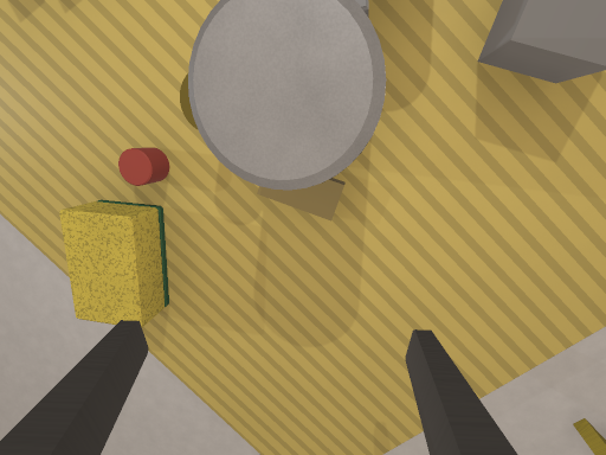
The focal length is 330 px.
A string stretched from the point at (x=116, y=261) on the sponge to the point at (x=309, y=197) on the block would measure 6 inches.
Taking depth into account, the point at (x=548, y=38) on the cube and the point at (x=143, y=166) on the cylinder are 9 inches apart.
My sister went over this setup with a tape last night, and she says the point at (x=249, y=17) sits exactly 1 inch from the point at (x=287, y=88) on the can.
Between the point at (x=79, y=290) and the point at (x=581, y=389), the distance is 64 inches.
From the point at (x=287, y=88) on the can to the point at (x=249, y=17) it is 1 inch.
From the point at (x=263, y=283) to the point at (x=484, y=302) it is 7 inches.
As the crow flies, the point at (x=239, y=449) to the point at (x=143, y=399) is 21 inches.
